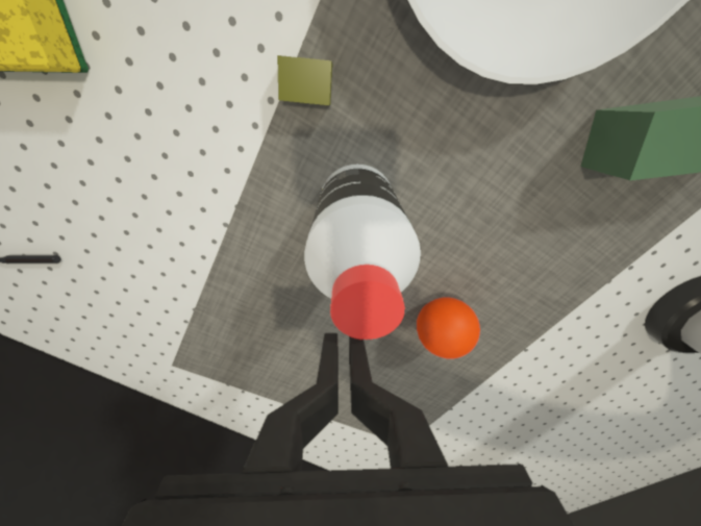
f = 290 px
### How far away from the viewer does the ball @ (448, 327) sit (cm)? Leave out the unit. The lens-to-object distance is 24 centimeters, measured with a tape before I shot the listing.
24

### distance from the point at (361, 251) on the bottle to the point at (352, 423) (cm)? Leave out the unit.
34.5

